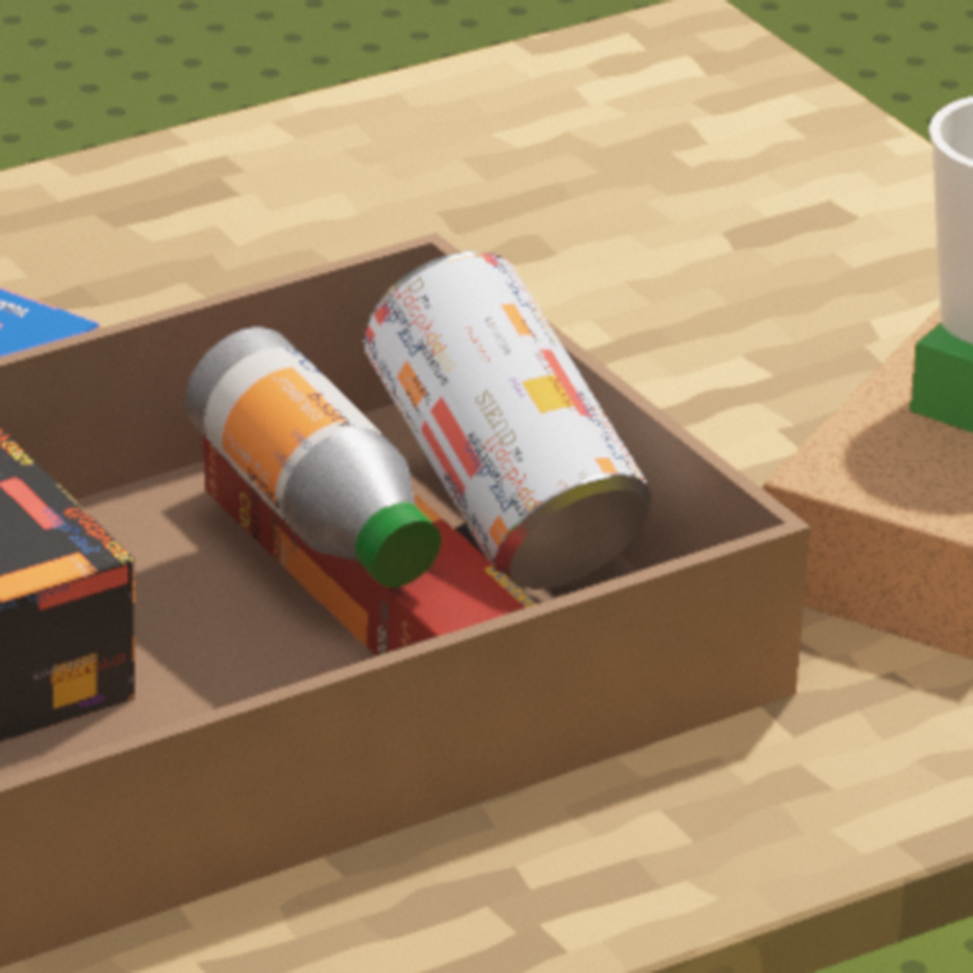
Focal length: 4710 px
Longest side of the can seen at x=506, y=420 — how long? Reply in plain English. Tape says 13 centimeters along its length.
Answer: 13 centimeters.
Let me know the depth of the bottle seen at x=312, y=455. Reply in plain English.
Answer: 174 centimeters.
